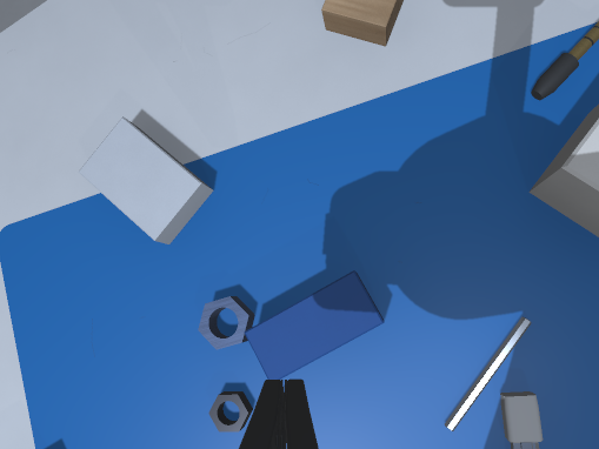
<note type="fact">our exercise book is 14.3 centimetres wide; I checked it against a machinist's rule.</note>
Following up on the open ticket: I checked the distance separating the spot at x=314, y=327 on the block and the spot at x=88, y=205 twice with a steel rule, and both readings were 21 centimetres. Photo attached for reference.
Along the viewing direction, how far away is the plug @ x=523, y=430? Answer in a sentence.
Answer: The depth is 30.4 centimetres.
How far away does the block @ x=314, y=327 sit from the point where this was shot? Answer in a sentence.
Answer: It's 31.4 centimetres away.
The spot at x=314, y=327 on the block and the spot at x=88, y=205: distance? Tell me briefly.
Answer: 21 centimetres
